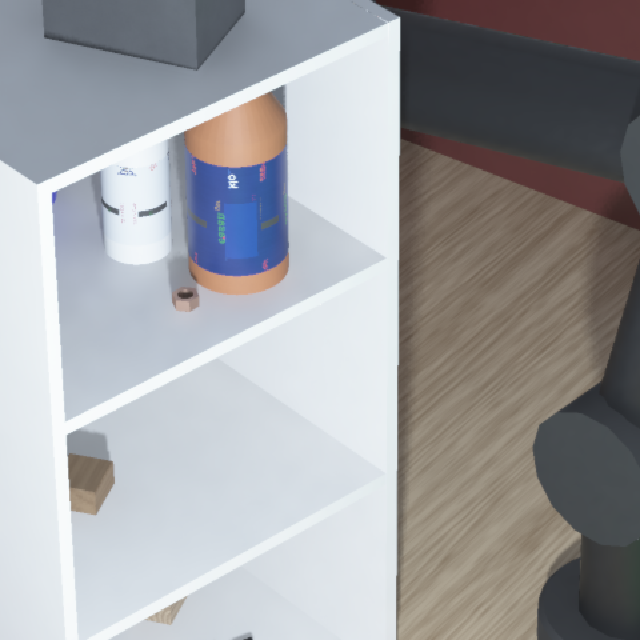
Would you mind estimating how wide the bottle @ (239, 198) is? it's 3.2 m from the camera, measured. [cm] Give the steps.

Distance from the camera = 320.0 cm (your figure)
Endpoints: (187, 195), (287, 191)
Size in pixels = √((287 - 187)² + (195 - 191)²) = 100 px
Focal length ≈ 3650 px
True size = distance from the camera × size in pixels / focal length = 320.0 × 100 / 3650 = 8.8 cm
